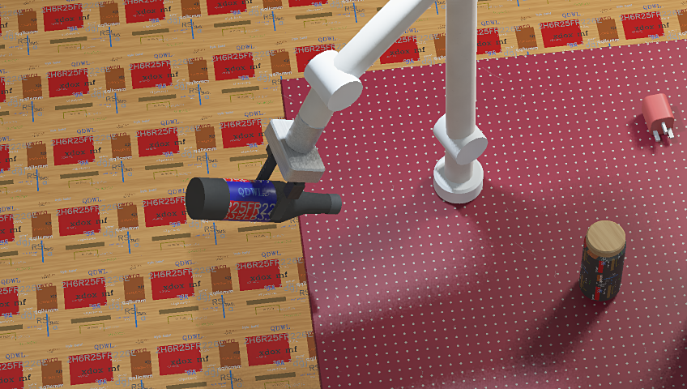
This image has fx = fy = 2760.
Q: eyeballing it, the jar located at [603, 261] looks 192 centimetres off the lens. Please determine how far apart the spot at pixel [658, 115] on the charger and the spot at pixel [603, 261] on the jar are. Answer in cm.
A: About 34 centimetres
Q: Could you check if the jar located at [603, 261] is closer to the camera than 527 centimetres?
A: Yes
